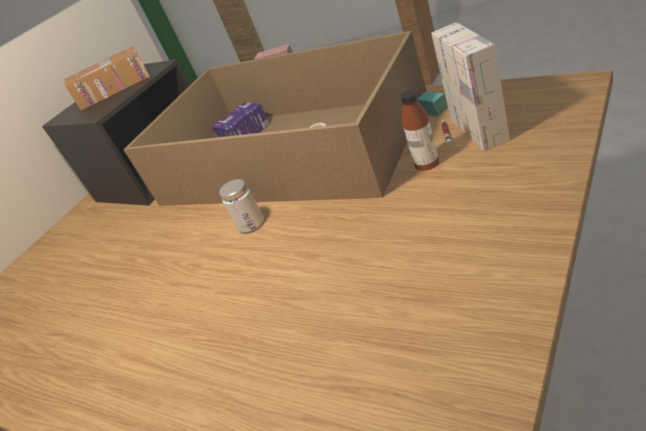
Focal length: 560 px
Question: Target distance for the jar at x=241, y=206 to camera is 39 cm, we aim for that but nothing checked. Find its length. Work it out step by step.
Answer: Distance from the camera: about 114.6 cm
Edge pixels: (228, 181), (254, 230)
Apparent size = sqrt((254 - 228)^2 + (230 - 181)^2) = 55 px
Physical size = distance from the camera * apparent size / focal length = 114.6 * 55 / 560 = 11.3 cm
